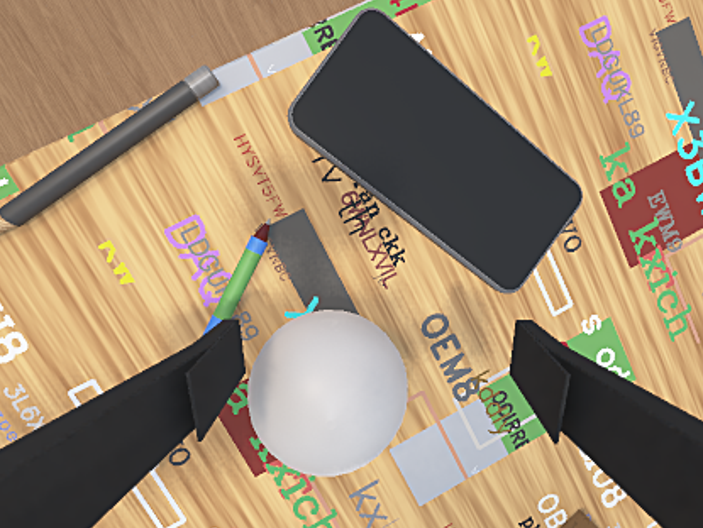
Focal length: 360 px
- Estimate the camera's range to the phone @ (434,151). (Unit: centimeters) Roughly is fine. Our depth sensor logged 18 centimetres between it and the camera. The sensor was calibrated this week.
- 18 centimetres.
